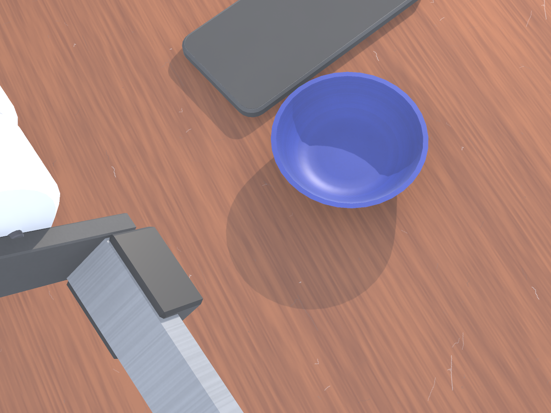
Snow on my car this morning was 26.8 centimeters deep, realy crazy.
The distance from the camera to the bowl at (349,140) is 56.5 centimeters.
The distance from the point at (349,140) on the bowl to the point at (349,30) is 7.8 centimeters.
